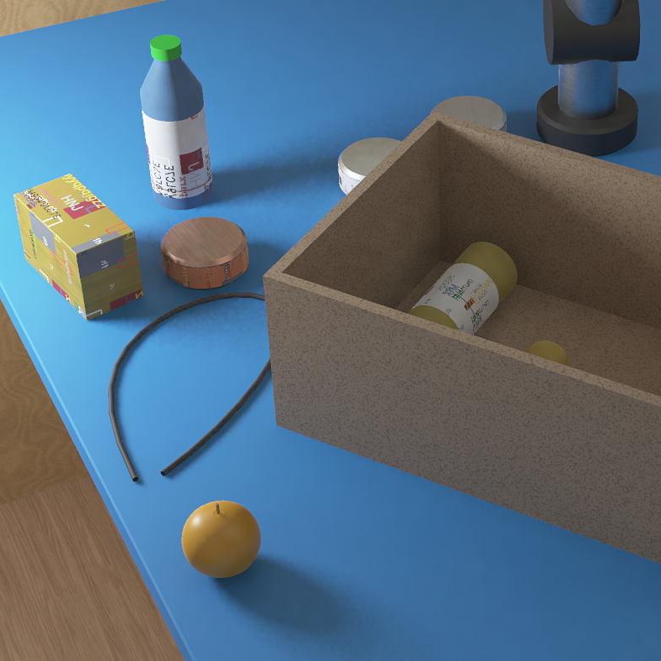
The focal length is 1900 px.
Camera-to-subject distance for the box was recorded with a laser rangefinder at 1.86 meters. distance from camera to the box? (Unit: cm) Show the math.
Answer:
Depth ≈ 186.0 cm (given)
There's nothing to calculate: the depth is 186.0 cm.
